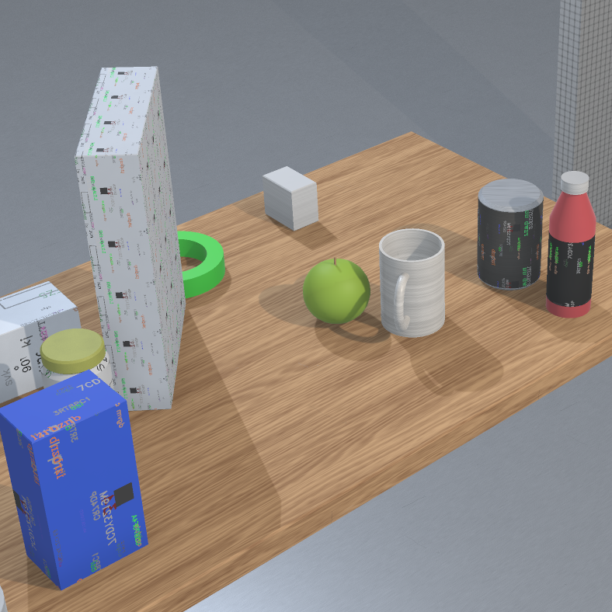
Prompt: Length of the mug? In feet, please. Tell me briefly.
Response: Approximately 0.4 feet.

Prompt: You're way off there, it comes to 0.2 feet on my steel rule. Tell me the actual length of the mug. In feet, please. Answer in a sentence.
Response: That's given as 0.2 feet.

